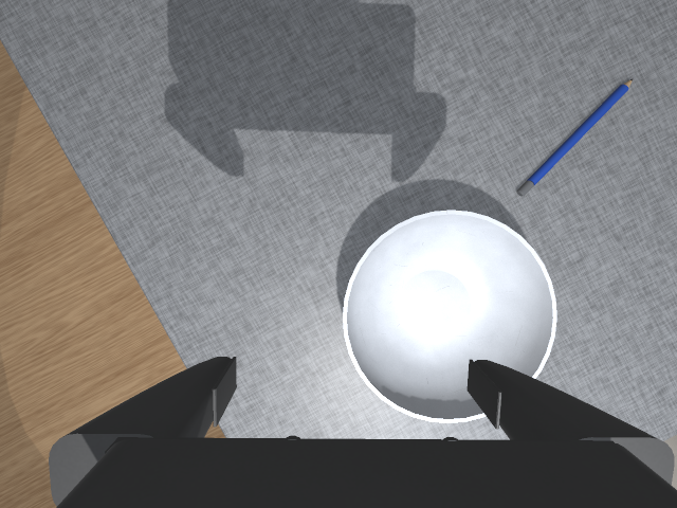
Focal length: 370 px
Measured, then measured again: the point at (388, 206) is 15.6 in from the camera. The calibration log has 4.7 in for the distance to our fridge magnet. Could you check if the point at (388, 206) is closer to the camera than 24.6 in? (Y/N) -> Y
